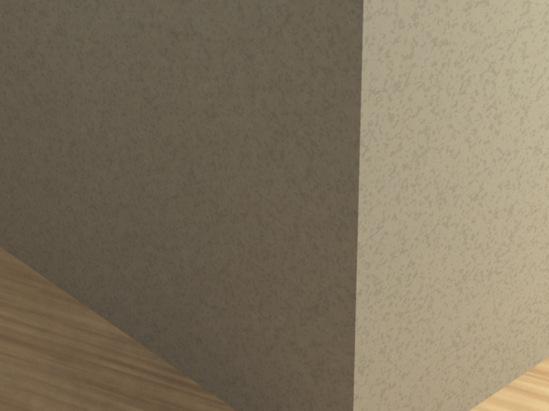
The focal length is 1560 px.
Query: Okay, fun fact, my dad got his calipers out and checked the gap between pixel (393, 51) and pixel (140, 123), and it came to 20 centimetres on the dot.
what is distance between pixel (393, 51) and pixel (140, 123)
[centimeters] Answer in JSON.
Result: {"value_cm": 20}
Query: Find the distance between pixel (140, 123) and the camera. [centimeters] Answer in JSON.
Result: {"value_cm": 88.7}
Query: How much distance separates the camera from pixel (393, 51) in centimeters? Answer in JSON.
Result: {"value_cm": 74}
